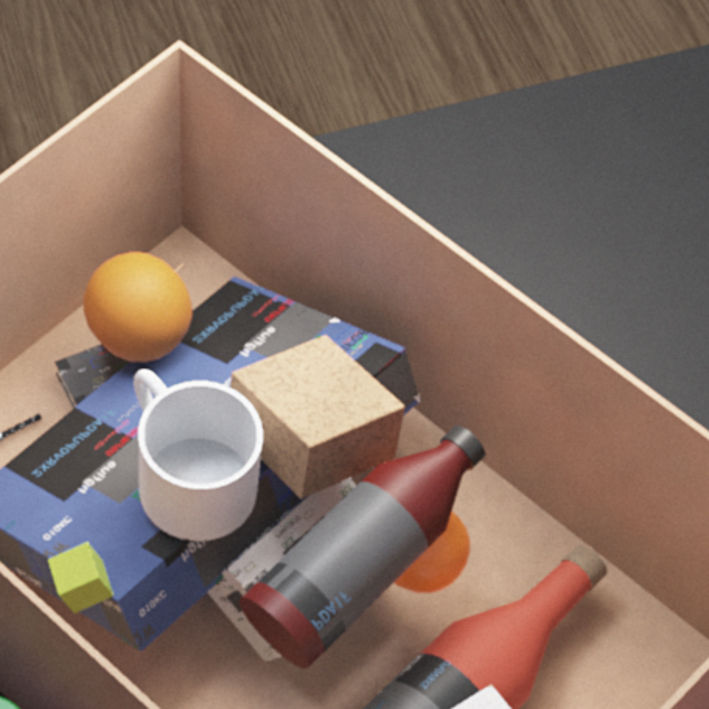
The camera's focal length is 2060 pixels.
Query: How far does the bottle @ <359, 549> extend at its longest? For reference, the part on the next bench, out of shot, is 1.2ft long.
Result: ~0.7ft
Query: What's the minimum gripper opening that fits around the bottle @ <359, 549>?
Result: ~0.2ft
